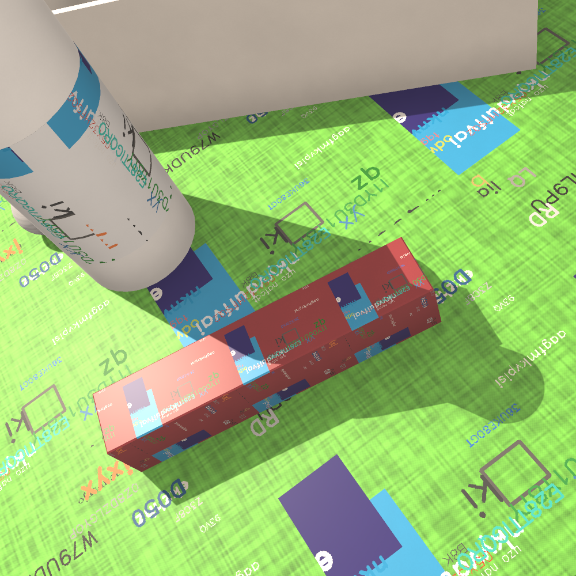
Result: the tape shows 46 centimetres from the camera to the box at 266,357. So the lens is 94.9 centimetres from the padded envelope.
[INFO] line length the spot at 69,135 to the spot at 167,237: 13.5 centimetres
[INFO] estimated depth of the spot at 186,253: 58.5 centimetres
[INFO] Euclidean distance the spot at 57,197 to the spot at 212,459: 21 centimetres
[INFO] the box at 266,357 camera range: 46 centimetres
